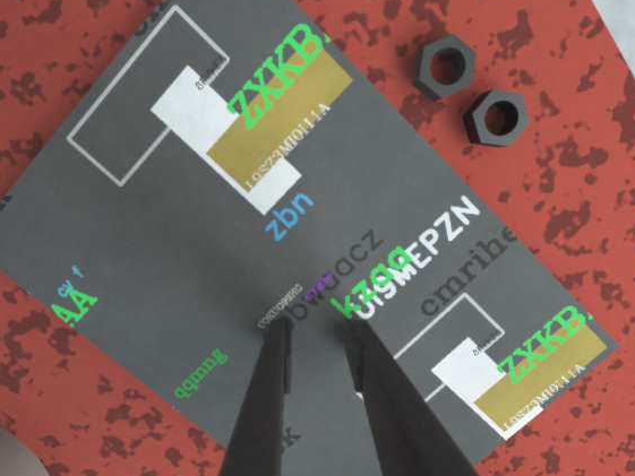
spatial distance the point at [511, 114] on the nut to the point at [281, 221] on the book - 4 inches
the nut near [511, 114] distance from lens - 6 inches
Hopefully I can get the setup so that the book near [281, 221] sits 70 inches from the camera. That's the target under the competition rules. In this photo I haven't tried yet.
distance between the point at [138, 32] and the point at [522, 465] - 10 inches
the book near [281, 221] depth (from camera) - 6 inches
